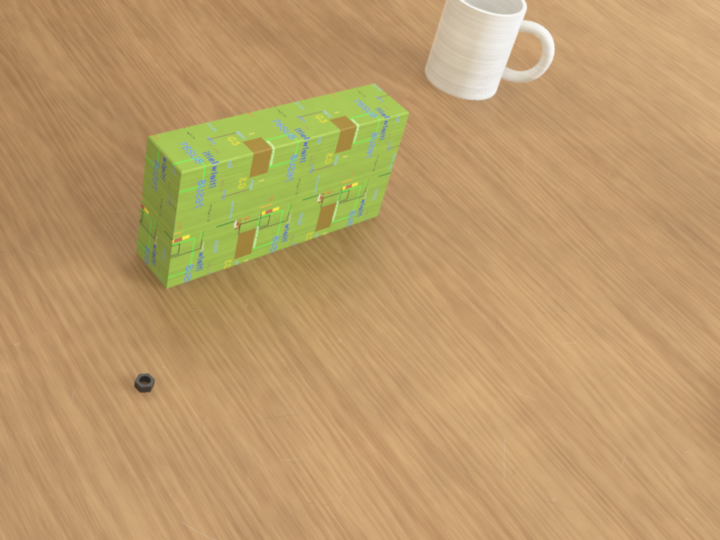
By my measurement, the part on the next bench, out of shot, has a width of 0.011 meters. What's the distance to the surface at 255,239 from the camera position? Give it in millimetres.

615 mm.

